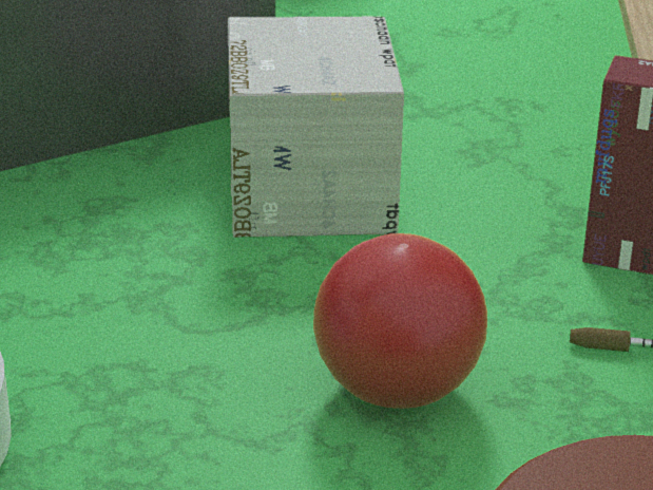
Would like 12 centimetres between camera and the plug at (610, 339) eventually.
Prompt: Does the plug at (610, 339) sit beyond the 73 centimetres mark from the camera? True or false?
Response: False

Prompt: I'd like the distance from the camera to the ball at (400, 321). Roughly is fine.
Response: 56 centimetres

